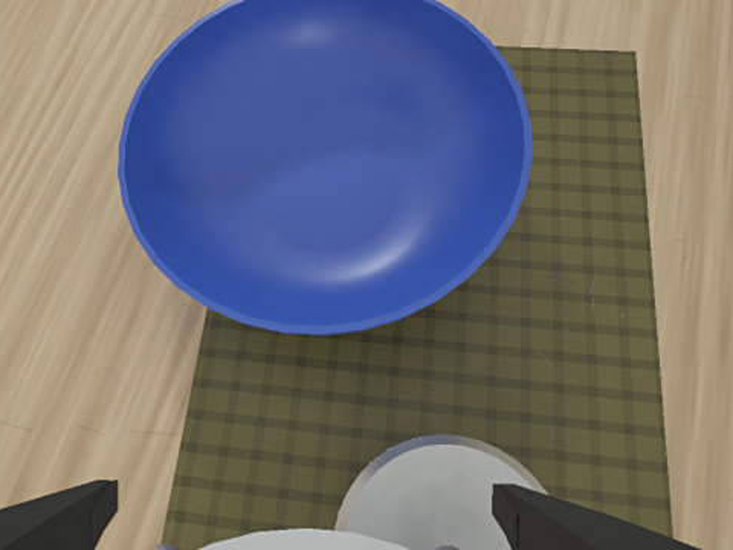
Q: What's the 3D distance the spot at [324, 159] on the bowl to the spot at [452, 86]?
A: I get 73 mm.
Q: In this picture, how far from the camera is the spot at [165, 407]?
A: Its depth is about 267 mm.
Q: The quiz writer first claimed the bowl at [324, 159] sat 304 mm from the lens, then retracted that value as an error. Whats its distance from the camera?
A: Approximately 306 mm.
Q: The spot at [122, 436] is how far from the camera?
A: I'd say 263 mm.
